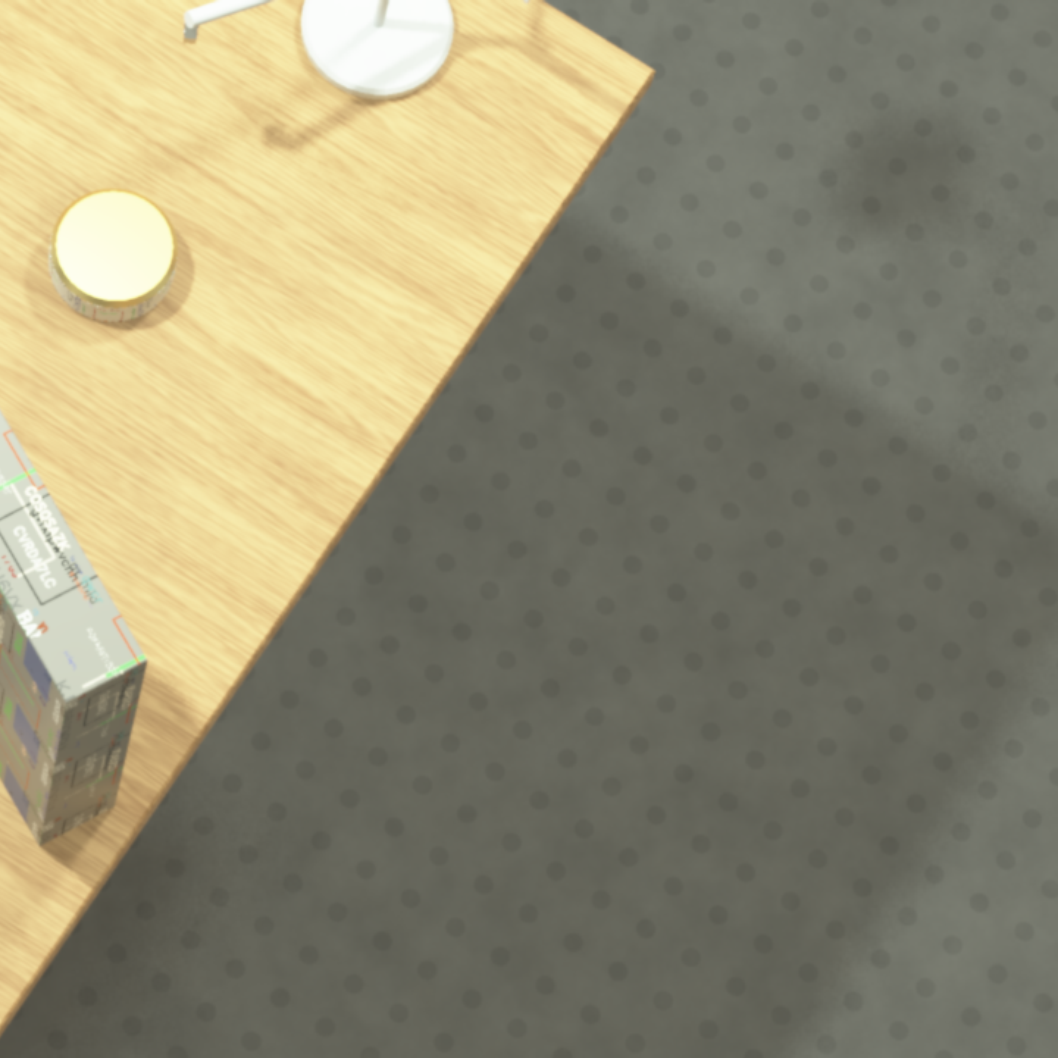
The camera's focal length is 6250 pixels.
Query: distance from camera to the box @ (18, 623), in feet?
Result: around 12.4 feet
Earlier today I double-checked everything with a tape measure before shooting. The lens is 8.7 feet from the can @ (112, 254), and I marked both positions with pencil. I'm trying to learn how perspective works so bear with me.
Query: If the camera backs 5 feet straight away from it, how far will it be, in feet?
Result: 13.7 feet
